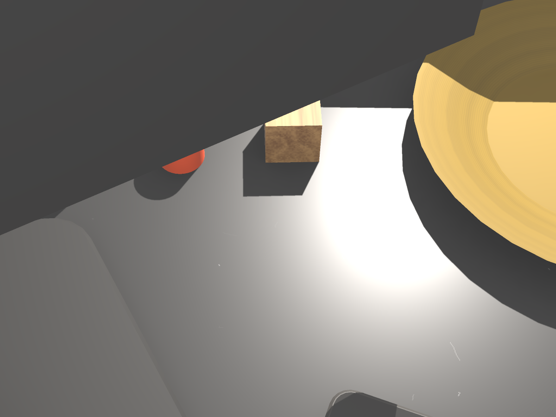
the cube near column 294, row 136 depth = 43 centimetres
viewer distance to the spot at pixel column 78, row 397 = 36 centimetres
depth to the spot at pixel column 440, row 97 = 46 centimetres
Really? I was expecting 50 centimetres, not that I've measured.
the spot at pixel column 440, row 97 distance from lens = 46 centimetres
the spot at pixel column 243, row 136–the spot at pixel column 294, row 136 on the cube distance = 4 centimetres
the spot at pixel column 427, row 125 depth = 44 centimetres
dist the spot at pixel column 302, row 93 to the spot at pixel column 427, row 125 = 15 centimetres
